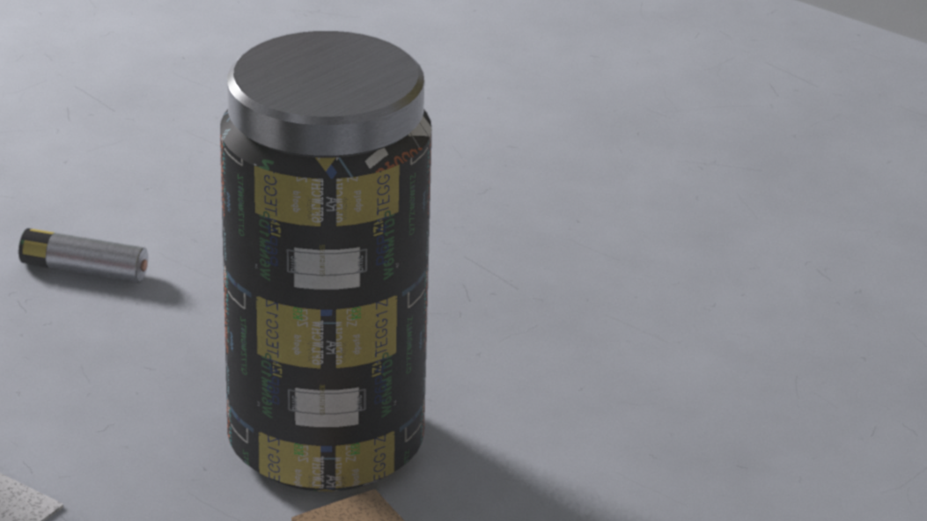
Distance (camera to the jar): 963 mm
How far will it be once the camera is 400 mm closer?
563 mm

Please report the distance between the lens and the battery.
1164 mm

